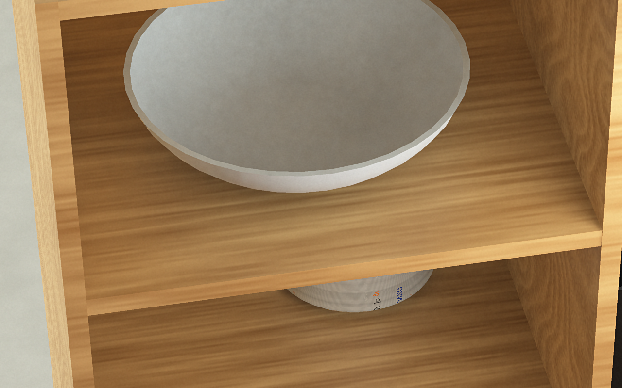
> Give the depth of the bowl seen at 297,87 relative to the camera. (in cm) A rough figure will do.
approx. 126 cm
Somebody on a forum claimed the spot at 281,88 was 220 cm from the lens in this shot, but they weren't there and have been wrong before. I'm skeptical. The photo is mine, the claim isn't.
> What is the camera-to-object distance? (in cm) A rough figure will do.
approx. 126 cm
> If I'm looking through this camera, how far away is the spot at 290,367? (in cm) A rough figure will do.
approx. 135 cm
